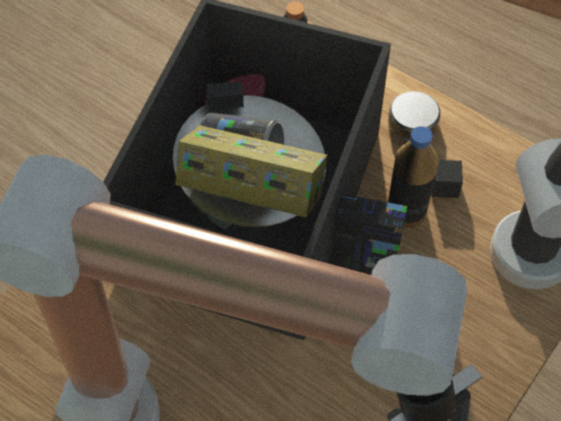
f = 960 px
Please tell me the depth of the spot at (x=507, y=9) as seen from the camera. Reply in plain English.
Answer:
Its depth is about 3.06 metres.
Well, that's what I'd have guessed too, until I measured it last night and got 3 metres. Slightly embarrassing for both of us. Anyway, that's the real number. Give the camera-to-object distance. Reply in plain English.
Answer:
The camera is 3 metres from the spot at (x=507, y=9).
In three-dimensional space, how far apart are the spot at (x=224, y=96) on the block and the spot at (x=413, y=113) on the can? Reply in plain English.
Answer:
I get 0.33 metres.
